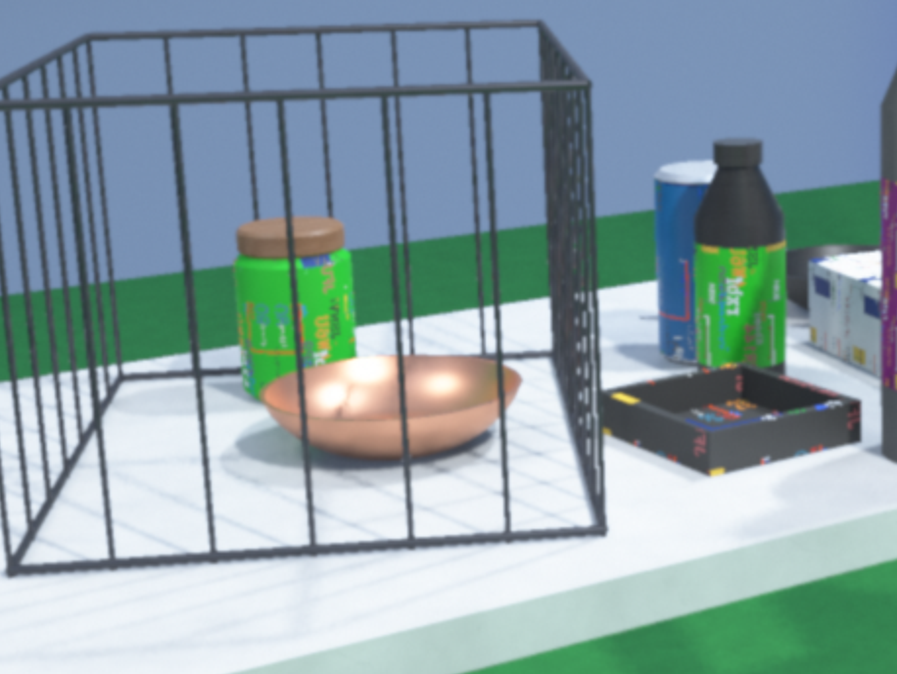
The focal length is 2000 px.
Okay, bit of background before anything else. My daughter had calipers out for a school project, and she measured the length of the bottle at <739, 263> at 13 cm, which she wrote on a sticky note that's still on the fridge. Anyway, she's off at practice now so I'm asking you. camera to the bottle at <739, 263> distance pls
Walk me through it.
Physical size = 13.0 cm, as given
Opposite edges: (737, 138), (741, 361)
Apparent size = √((741 - 737)² + (361 - 138)²) = 223 px
Depth = focal length · physical size / apparent size = 2000 · 13.0 / 223 = 116.6 cm
